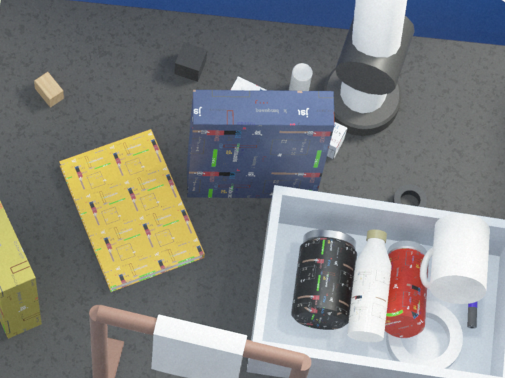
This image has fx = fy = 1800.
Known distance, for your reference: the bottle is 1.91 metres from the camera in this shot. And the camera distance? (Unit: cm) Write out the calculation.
Depth = 191.0 cm (as stated)
So the depth is 191.0 cm.
